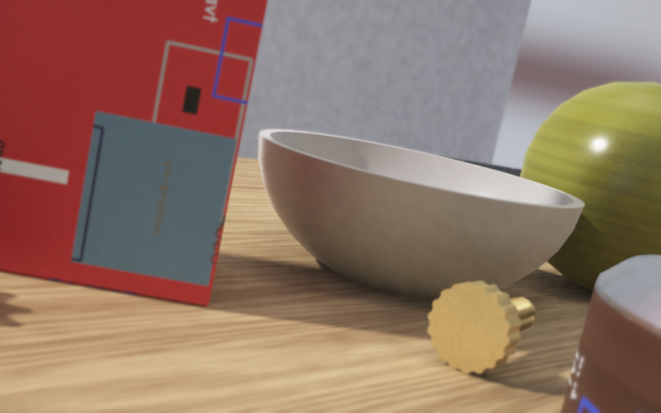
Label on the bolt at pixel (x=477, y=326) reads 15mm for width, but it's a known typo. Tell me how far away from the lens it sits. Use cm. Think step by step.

True size ≈ 1.9 cm
Edge pixels: (433, 308), (515, 345)
Size in pixels = √((515 - 433)² + (345 - 308)²) = 90 px
Focal length ≈ 880 px
Depth = focal length × true size / size in pixels = 880 × 1.9 / 90 = 18.6 cm
